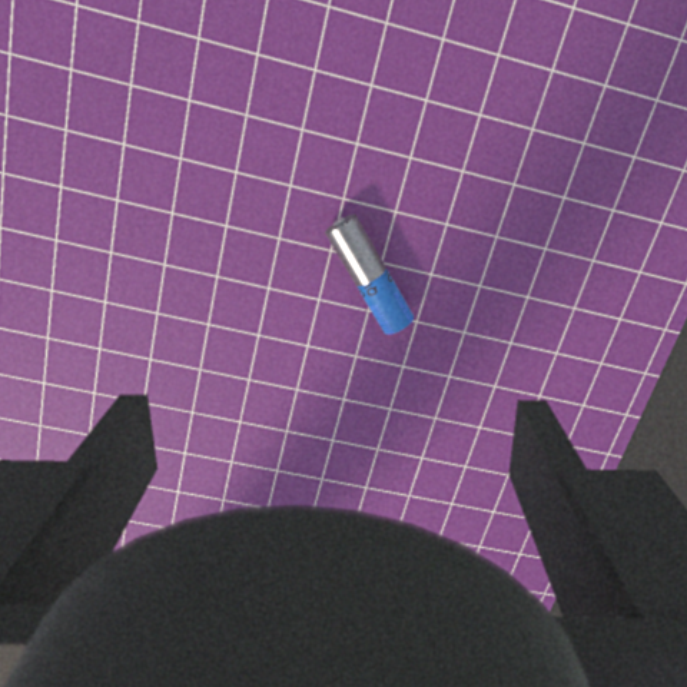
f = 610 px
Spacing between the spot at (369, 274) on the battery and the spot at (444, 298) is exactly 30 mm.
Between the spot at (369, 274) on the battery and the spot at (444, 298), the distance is 30 mm.
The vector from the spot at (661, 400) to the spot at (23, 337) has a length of 220 mm.
